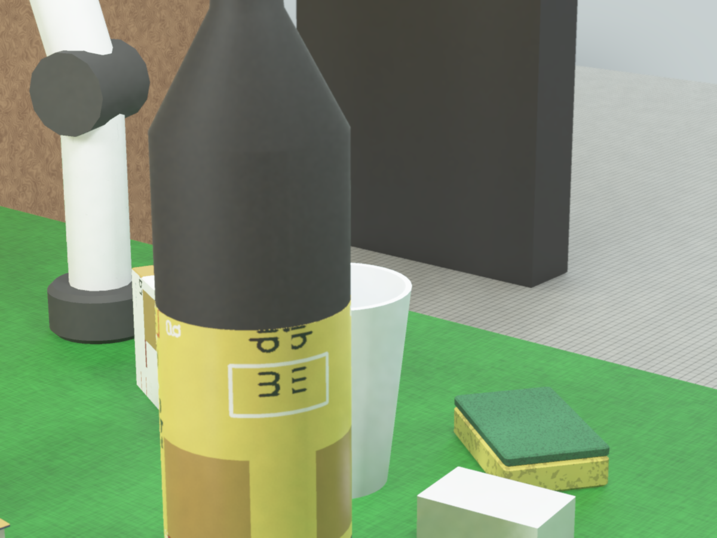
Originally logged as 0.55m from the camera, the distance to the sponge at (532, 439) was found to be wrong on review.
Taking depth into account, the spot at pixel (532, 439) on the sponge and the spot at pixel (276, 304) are 0.27m apart.
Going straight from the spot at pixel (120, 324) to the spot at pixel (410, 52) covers 2.48m.
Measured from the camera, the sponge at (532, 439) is 0.92m away.
